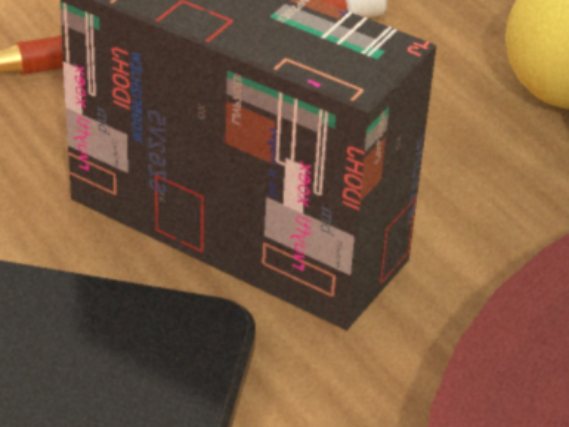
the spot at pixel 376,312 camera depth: 0.39 m
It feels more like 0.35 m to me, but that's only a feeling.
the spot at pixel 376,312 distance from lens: 0.39 m
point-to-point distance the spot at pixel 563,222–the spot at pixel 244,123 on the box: 0.1 m
